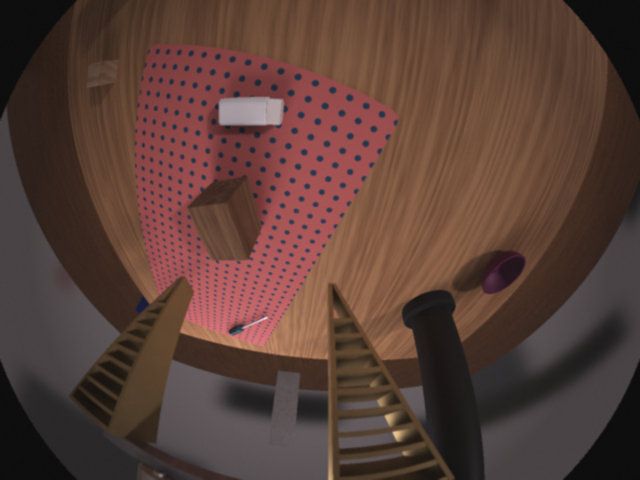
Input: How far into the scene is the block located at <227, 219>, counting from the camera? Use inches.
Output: roughly 6 inches
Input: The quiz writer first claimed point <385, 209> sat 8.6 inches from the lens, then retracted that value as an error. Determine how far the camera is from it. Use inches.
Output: roughly 7.8 inches
